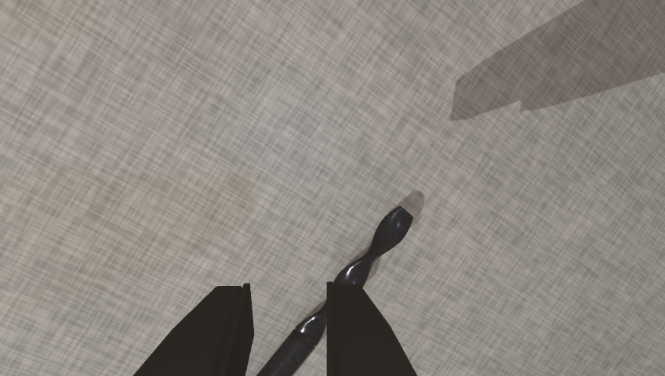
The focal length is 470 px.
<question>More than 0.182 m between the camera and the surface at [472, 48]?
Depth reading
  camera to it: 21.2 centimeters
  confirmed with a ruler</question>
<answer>Yes.</answer>
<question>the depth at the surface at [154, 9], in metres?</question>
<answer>0.177 m.</answer>
